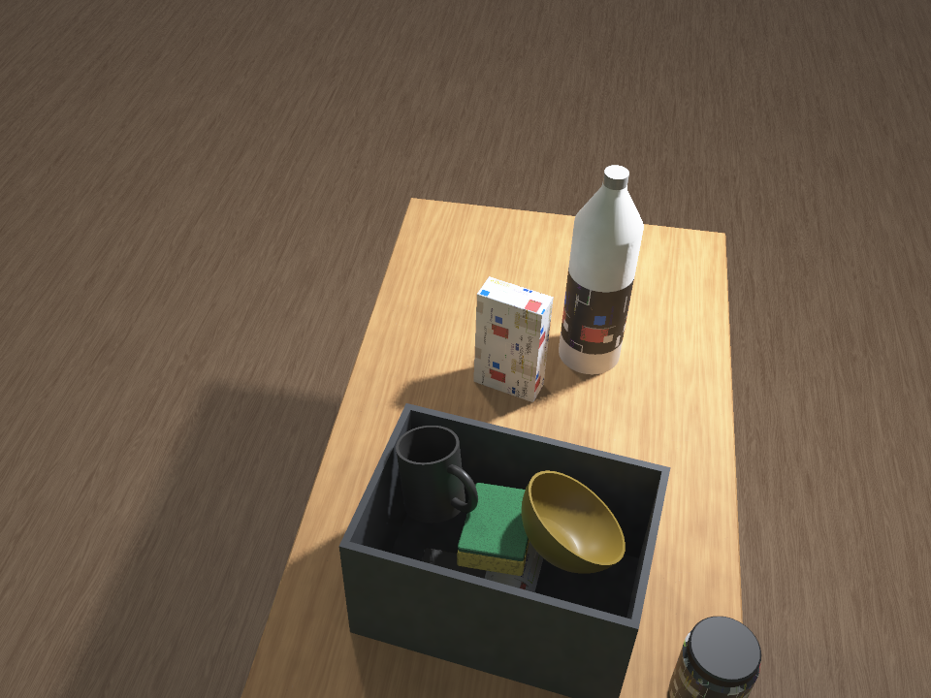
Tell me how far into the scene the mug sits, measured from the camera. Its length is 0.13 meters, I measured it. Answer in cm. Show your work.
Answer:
Actual size: about 13.0 cm (as stated)
Endpoints: (415, 428), (448, 519)
Size in pixels = sqrt((448 - 415)^2 + (519 - 428)^2) = 97 px
Focal length: about 980 px
Distance from the camera = focal length * actual size / size in pixels = 980 * 13.0 / 97 = 131.3 cm
